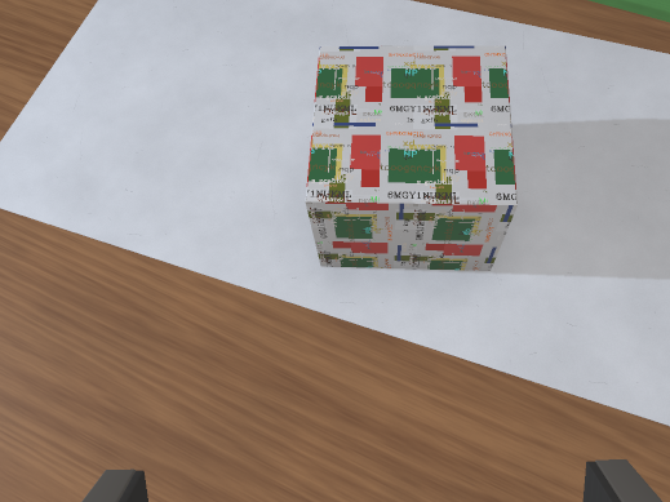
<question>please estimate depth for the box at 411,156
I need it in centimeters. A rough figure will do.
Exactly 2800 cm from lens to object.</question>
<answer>I think there's been a mix-up: it looks like 33 cm, not 2800 cm.</answer>
